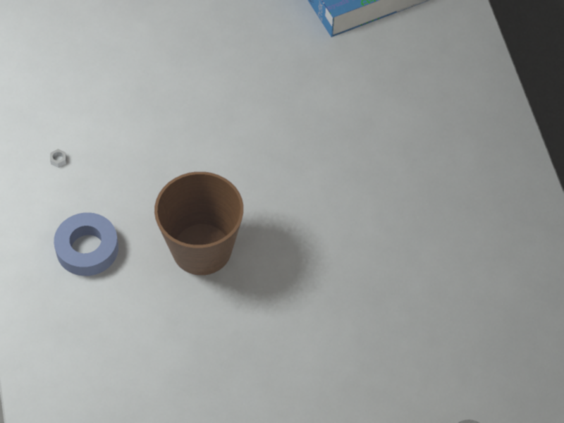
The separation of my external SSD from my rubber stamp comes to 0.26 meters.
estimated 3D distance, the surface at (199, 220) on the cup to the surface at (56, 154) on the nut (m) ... 0.17
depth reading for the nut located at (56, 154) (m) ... 1.43
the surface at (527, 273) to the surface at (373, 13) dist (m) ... 0.35
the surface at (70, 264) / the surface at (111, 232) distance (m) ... 0.05
